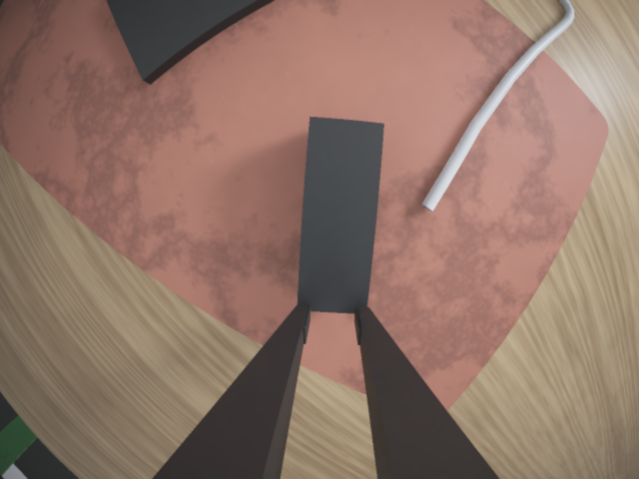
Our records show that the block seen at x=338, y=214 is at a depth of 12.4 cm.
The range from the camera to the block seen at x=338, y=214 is 12.4 cm.
